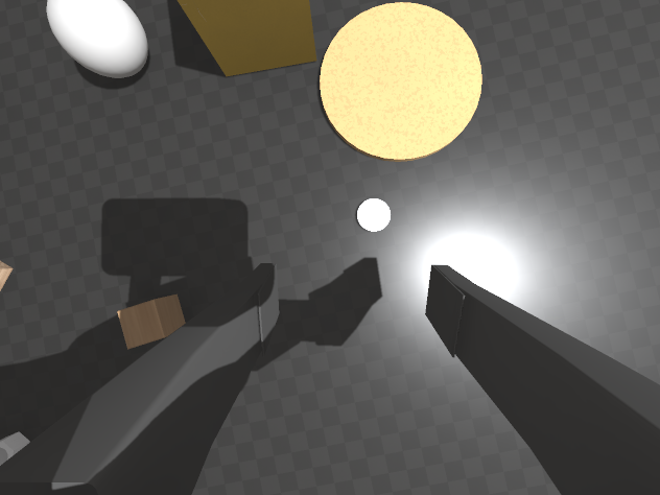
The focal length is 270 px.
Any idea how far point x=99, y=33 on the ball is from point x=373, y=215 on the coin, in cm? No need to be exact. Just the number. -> 17
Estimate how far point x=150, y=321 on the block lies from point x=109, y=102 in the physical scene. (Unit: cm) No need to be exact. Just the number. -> 14
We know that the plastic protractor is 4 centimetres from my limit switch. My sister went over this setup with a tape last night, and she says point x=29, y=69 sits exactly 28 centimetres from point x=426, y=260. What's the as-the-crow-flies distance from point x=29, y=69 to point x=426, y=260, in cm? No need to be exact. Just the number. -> 28
